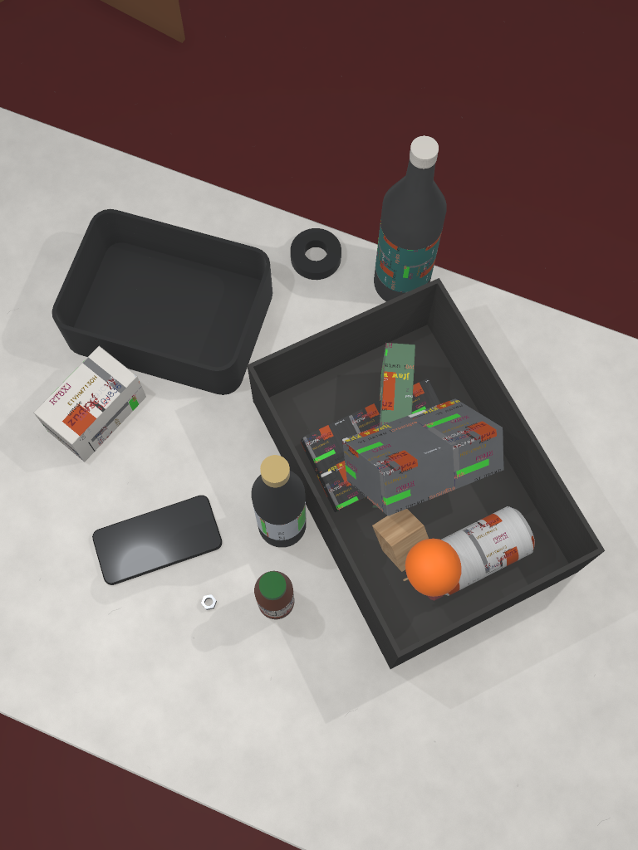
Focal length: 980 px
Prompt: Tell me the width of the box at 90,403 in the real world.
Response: 4.7 in.

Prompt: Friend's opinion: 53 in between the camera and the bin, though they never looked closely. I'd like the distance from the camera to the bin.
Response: 52 in.

